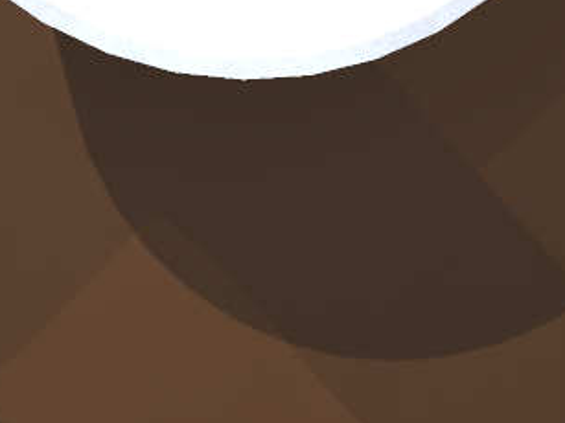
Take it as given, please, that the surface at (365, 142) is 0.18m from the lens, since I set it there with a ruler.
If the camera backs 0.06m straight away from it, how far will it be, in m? 0.24m.
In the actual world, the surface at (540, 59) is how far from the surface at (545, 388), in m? 0.069m.
